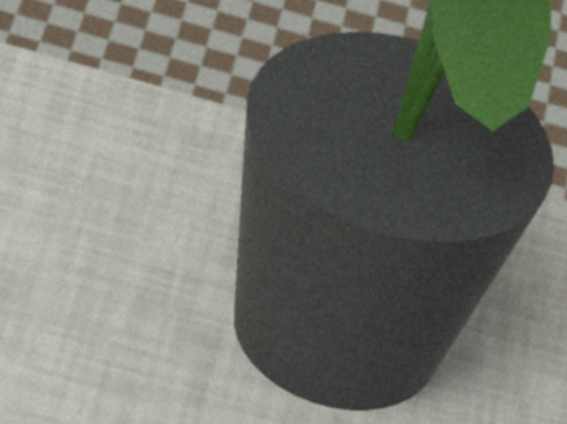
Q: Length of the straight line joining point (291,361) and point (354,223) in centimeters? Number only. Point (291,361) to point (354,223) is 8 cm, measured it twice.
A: 8
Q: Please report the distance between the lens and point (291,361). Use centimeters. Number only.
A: 106.3
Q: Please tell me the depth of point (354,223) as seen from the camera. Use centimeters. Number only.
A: 100.1
